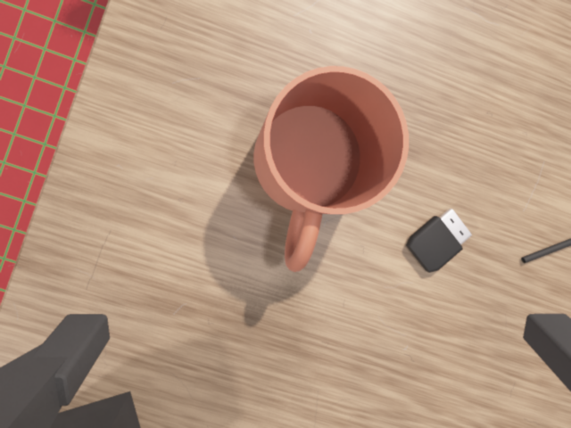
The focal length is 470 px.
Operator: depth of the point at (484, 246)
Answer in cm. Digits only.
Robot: 34.7
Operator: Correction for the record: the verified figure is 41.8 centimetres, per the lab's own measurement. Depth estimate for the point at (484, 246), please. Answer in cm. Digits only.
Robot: 41.8
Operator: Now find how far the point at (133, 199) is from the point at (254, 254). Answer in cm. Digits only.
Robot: 10.8
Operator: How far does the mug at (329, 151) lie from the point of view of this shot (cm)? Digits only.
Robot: 39.5
